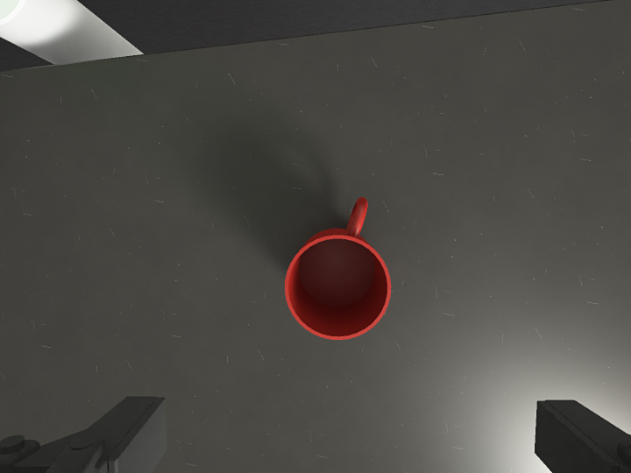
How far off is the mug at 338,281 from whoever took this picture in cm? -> 44.7cm
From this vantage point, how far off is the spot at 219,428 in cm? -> 47cm
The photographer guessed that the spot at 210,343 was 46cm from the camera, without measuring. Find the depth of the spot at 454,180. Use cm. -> 43.7cm
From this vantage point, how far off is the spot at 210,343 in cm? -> 46.3cm
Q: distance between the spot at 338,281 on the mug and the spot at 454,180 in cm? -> 16.8cm
